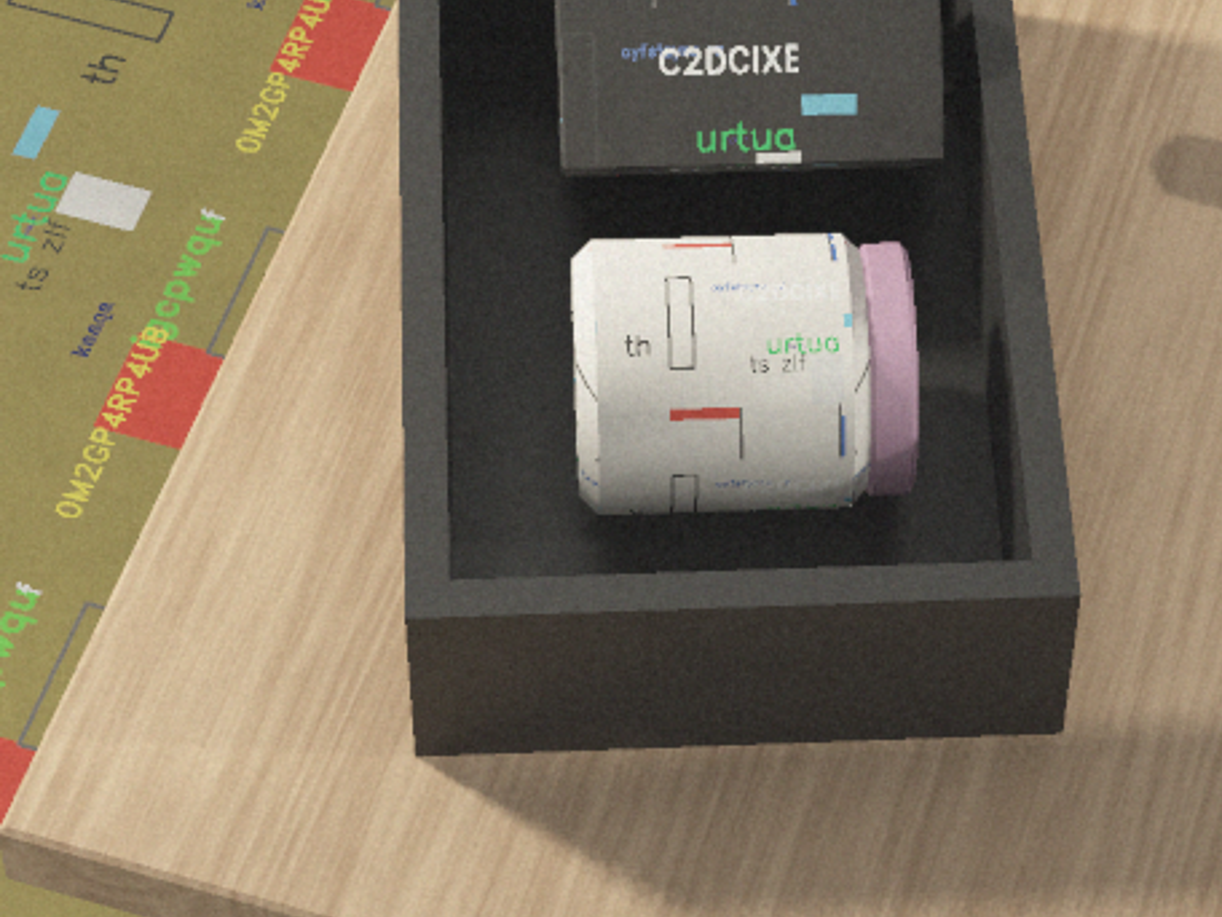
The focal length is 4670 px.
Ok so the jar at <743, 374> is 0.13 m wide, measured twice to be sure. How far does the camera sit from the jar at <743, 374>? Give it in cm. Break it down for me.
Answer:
Real size ~ 13.0 cm (given)
Opposite edges: (574, 378), (914, 368)
Size in the image = sqrt((914 - 574)**2 + (378 - 368)**2) = 340 px
Distance = focal length * real size / size in the image = 4670 * 13.0 / 340 = 178.6 cm
